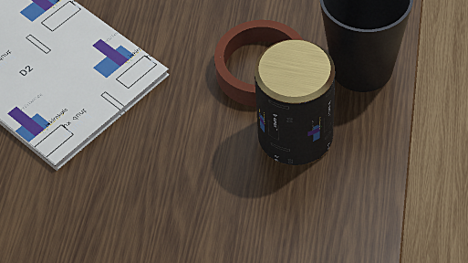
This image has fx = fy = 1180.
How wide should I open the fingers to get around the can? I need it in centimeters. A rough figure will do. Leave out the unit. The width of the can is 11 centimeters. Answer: 11
